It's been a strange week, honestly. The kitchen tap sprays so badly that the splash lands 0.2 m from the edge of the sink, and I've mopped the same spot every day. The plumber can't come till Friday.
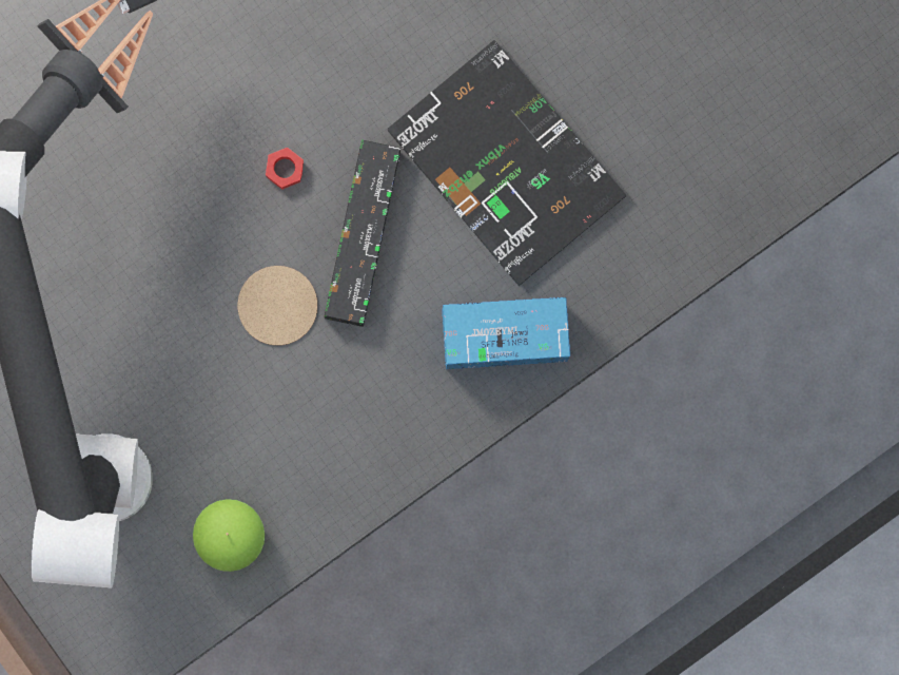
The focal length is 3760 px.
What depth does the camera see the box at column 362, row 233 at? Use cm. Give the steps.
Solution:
Actual size ≈ 4.3 cm
Edges: (343, 229), (381, 237)
Size in the image = √((381 − 343)² + (237 − 229)²) = 39 px
Depth = focal length × actual size ÷ size in the image = 3760 × 4.3 ÷ 39 = 414.6 cm
